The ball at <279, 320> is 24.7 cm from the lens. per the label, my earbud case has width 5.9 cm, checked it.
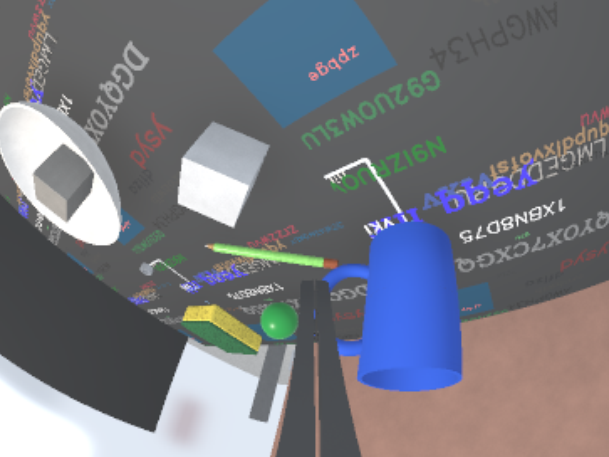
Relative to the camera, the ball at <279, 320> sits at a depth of 24.7 cm.
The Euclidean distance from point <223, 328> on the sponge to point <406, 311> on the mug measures 24.4 cm.
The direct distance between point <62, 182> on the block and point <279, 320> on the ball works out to 20.9 cm.
